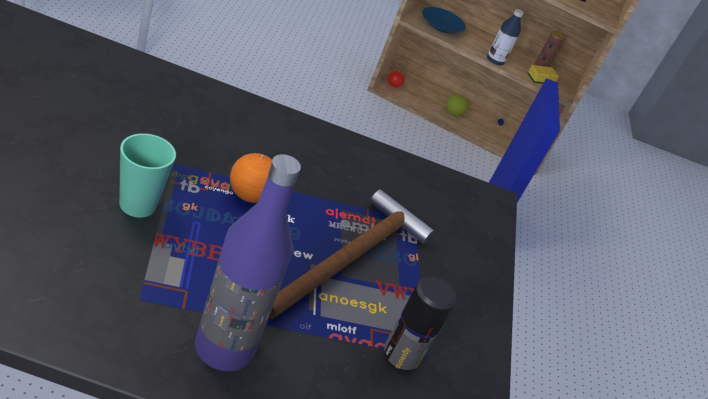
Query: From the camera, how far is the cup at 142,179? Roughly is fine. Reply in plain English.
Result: The camera sees the cup at 142,179 at a depth of 1.08 meters.
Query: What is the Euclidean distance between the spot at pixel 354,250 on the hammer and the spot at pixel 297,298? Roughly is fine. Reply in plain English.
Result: The 3D distance between the spot at pixel 354,250 on the hammer and the spot at pixel 297,298 comes to 0.13 meters.
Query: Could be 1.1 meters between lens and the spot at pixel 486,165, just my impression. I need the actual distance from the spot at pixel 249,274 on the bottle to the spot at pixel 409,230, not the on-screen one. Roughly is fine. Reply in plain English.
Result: The direct distance between the spot at pixel 249,274 on the bottle and the spot at pixel 409,230 works out to 0.44 meters.
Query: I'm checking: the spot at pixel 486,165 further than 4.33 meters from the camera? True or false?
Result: False
